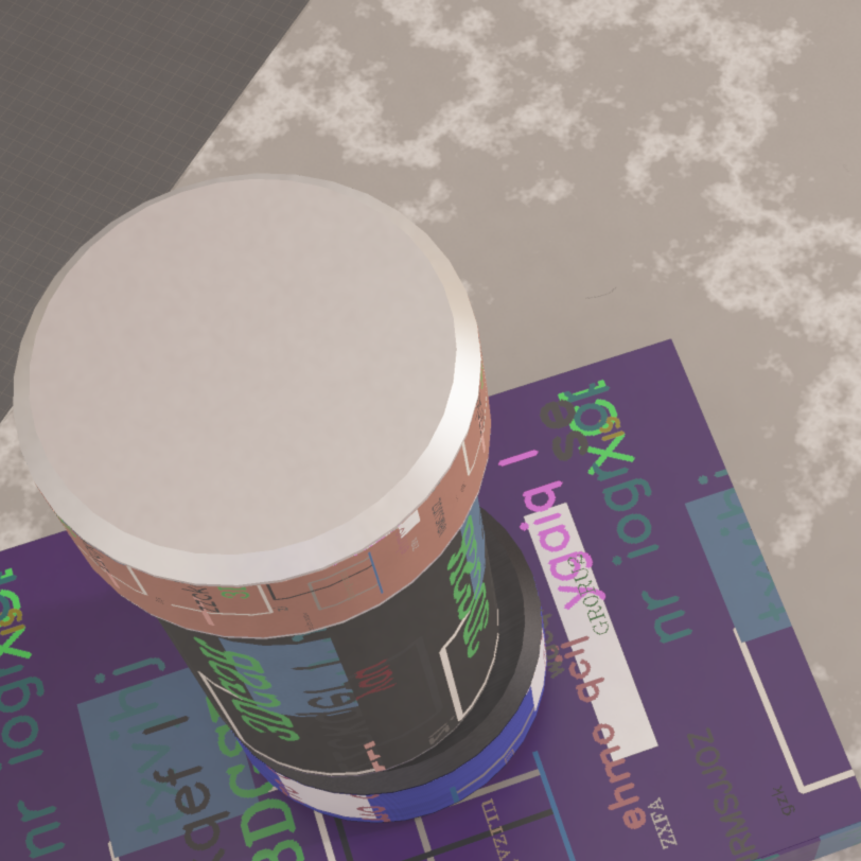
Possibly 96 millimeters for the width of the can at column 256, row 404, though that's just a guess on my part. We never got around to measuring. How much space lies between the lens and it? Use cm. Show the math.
Physical size ≈ 8.4 cm
Opposite edges: (69, 533), (454, 271)
Size in pixels = √((454 − 69)² + (533 − 271)²) = 466 px
Focal length ≈ 1920 px
Distance = focal length × physical size / size in pixels = 1920 × 8.4 / 466 = 34.6 cm
